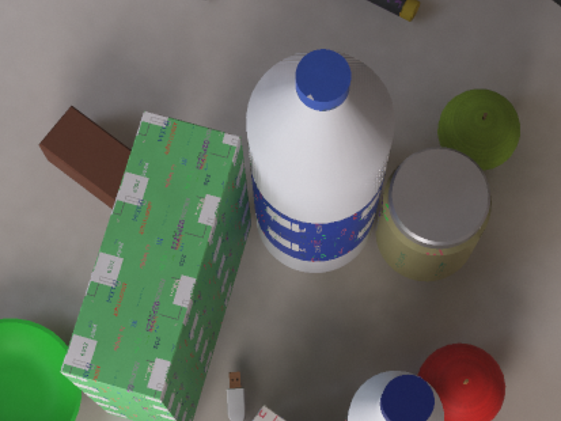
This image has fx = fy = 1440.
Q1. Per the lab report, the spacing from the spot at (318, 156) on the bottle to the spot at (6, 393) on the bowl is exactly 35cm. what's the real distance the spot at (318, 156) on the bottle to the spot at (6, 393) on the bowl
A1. 35cm

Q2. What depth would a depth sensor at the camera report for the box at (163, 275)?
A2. about 83cm

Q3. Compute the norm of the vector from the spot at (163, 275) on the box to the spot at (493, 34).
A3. about 39.3cm

